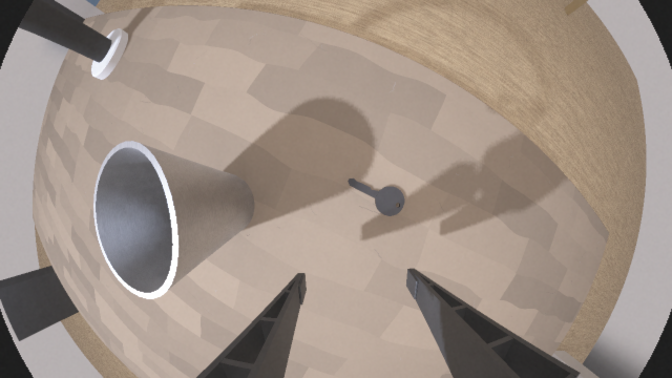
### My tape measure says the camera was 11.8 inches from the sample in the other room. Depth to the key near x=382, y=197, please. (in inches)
6.9 inches.

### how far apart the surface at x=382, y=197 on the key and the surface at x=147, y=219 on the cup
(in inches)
7 inches.

